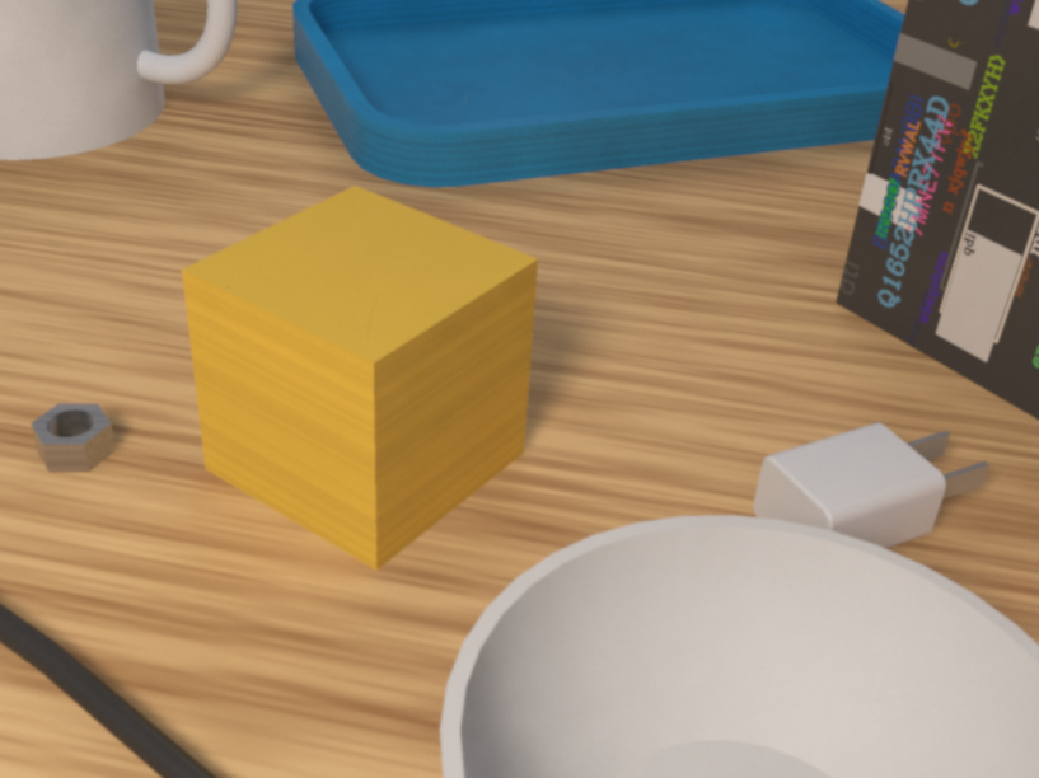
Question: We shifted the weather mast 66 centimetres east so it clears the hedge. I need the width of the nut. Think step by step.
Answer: Depth ≈ 28.8 cm
Edges: (35, 443), (111, 431)
Span in pixels = √((111 - 35)² + (443 - 431)²) = 77 px
Focal length ≈ 1240 px
True span = depth × span in pixels / focal length = 28.8 × 77 / 1240 = 1.8 cm
